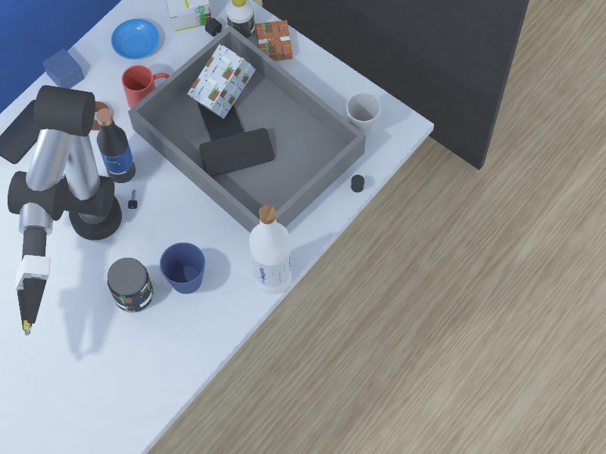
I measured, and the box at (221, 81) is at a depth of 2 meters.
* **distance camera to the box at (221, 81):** 2 meters
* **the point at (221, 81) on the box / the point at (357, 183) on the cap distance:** 0.29 meters
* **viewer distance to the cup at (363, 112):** 2.06 meters
